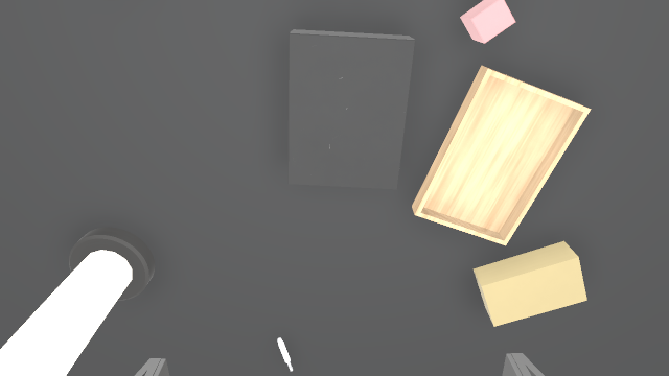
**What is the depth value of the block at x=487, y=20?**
35.6 centimetres

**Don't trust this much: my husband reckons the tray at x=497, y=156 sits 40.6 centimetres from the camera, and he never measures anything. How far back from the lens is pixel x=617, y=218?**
47.4 centimetres

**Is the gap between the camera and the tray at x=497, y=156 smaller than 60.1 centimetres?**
yes

